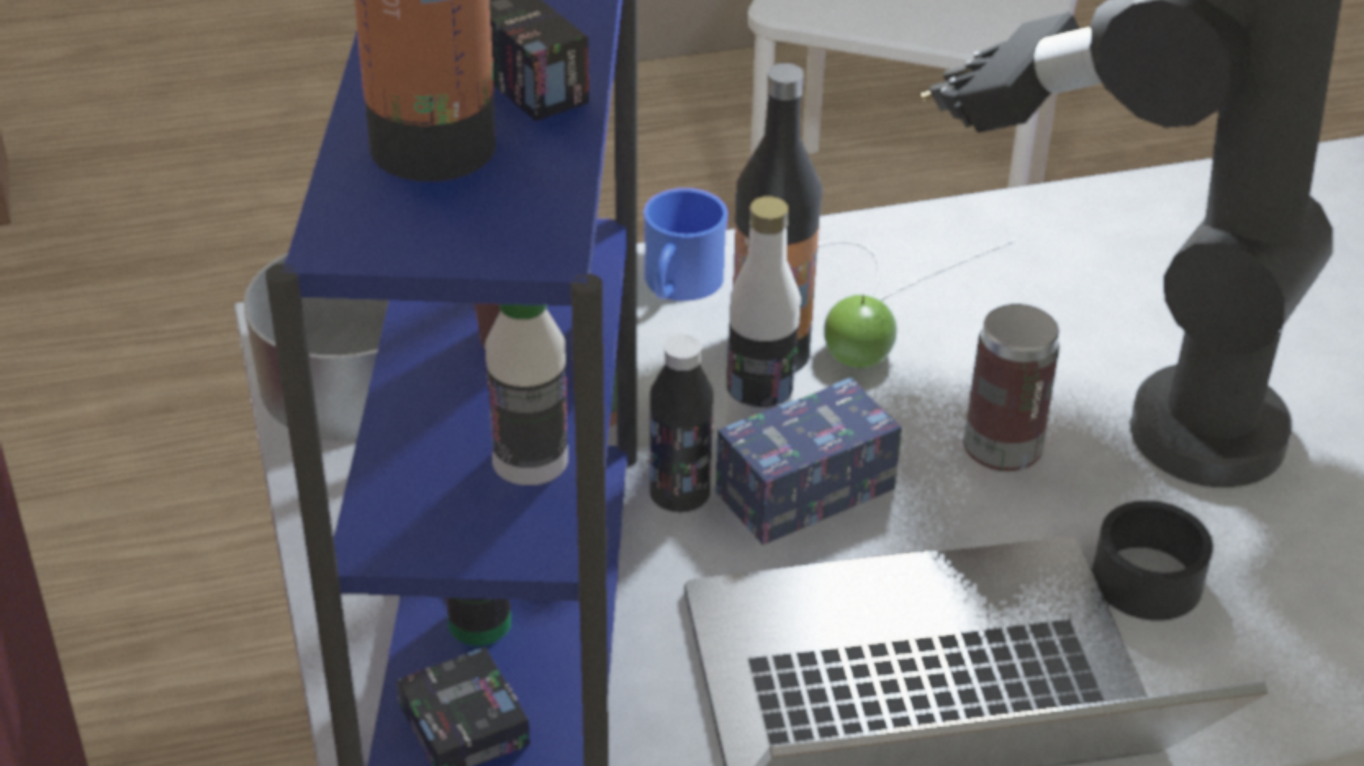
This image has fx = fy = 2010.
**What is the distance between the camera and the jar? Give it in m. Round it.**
Maybe 1.7 meters.

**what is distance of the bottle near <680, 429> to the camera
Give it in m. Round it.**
1.6 meters, roughly.

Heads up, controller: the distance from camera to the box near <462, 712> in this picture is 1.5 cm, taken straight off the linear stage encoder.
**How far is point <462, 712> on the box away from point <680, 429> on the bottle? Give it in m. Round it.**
Approximately 0.3 meters.

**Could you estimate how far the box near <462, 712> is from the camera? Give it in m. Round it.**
I think there's been a mix-up: it looks like 1.5 meters, not 1.5 cm.

